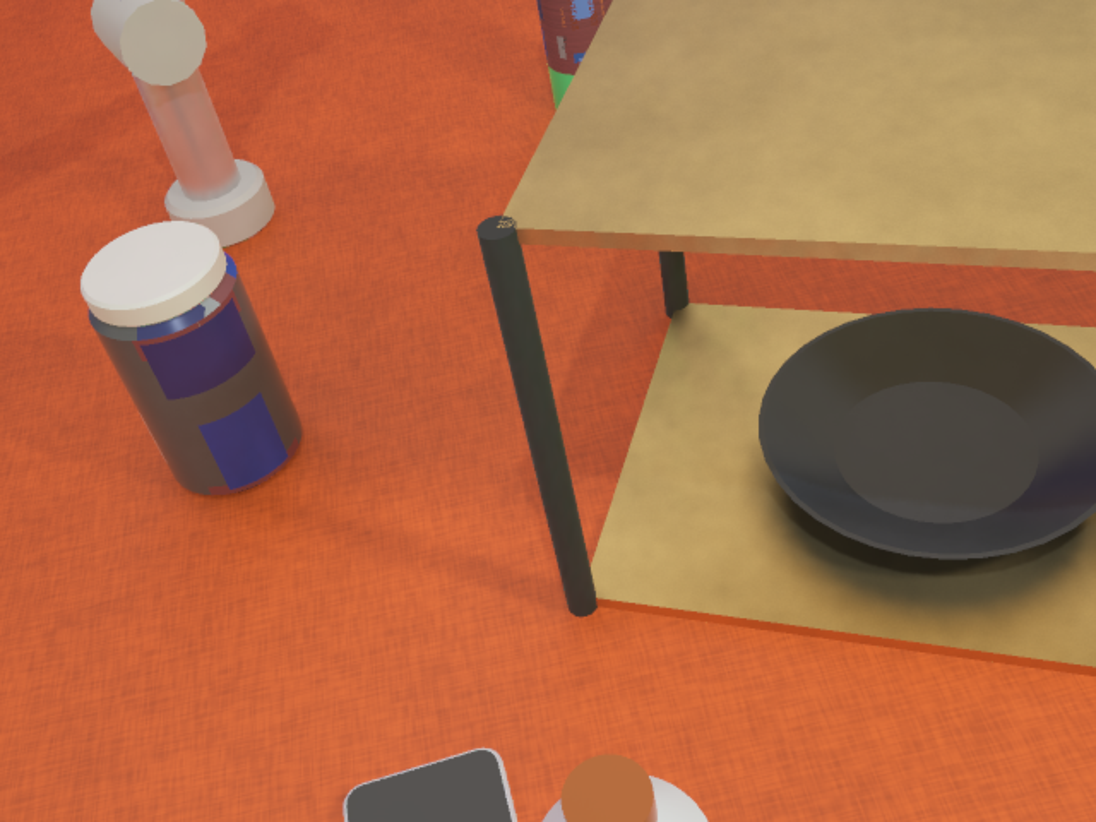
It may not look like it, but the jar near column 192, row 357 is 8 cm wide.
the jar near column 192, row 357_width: 8 cm
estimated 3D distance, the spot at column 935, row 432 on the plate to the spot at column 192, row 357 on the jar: 40 cm
